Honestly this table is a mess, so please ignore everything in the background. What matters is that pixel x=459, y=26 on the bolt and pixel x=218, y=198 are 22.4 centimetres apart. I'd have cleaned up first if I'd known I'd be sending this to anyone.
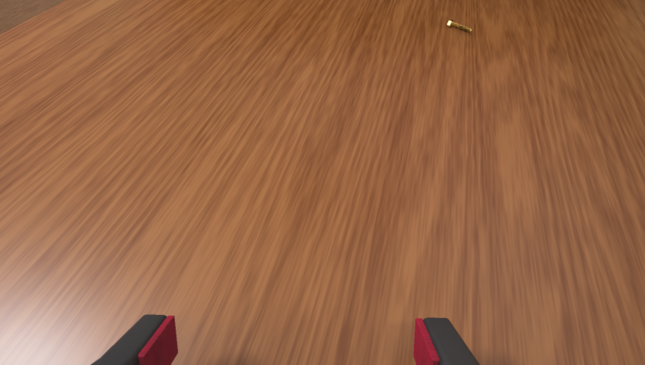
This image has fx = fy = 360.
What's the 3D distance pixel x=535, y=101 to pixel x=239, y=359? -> 20.6 centimetres
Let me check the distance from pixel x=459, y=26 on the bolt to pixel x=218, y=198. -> 22.4 centimetres
